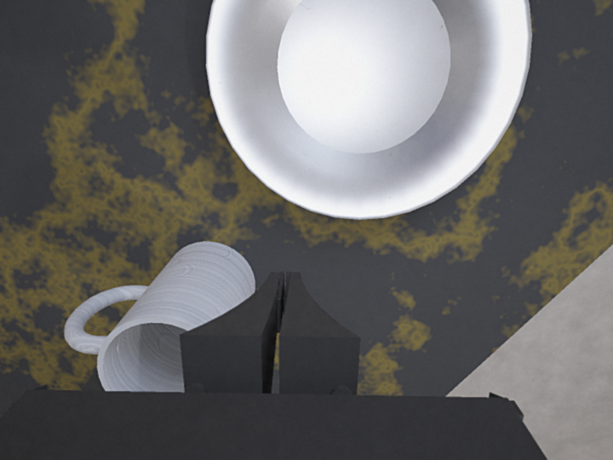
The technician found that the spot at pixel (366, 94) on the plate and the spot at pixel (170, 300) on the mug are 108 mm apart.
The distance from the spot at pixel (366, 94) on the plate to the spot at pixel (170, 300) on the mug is 108 mm.
